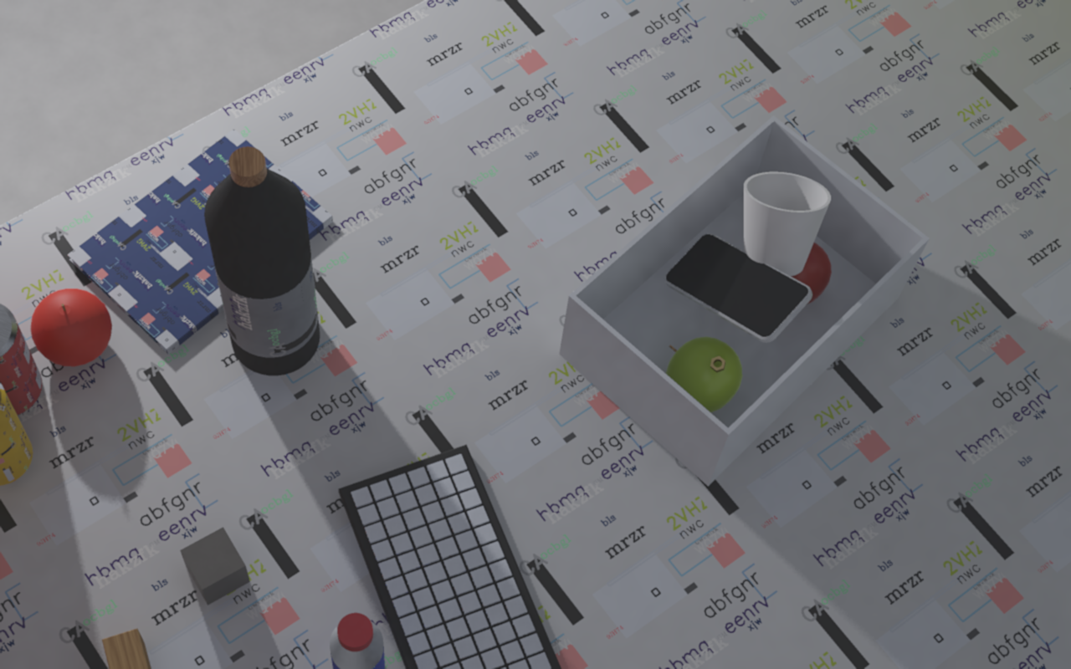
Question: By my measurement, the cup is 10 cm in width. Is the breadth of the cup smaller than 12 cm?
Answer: yes

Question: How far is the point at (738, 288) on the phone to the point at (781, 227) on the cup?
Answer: approx. 10 cm

